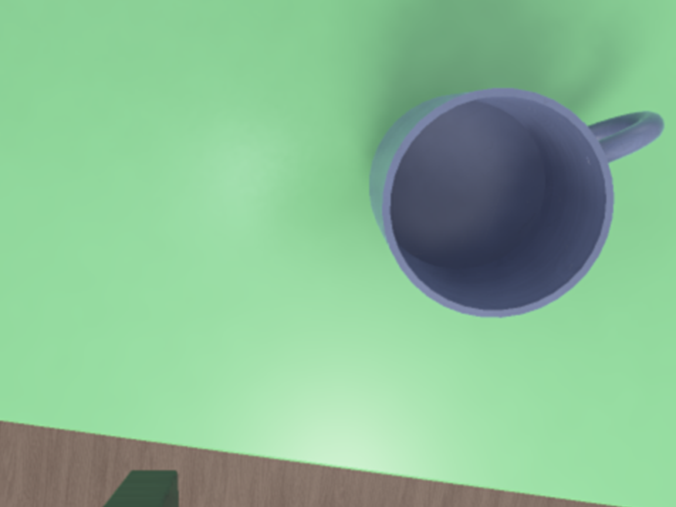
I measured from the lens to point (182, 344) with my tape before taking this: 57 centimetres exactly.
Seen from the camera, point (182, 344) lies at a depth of 57 centimetres.
